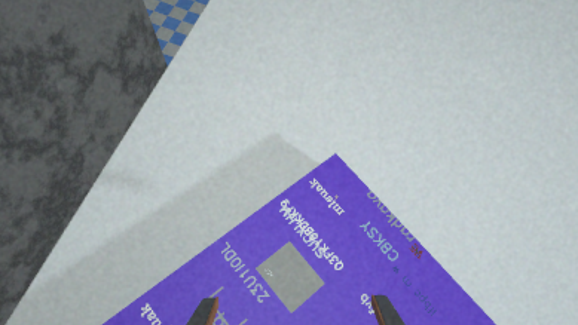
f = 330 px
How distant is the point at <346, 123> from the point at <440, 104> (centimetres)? 9 cm.
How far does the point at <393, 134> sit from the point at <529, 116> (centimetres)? 13 cm.
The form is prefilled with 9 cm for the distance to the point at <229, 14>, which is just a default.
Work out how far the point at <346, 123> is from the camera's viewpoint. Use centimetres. 27 cm.
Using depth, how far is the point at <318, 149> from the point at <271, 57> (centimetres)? 9 cm.
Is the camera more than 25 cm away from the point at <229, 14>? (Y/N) Y.
